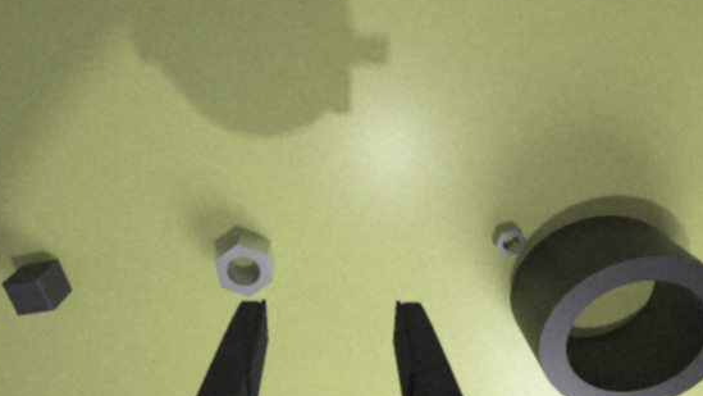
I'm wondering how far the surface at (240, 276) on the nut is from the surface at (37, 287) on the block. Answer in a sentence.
The segment joining the surface at (37, 287) on the block and the surface at (240, 276) on the nut has a length of 0.119 m.
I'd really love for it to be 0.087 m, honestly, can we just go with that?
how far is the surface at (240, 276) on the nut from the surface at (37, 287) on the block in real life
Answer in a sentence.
The straight-line distance between the surface at (37, 287) on the block and the surface at (240, 276) on the nut is 0.119 m.
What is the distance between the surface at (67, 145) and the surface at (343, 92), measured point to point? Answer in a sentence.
The 3D distance between the surface at (67, 145) and the surface at (343, 92) comes to 0.162 m.
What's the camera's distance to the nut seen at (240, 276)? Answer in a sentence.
The range from the camera to the nut seen at (240, 276) is 0.291 m.
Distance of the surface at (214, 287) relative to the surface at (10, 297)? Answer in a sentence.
Taking depth into account, the surface at (10, 297) and the surface at (214, 287) are 0.119 m apart.
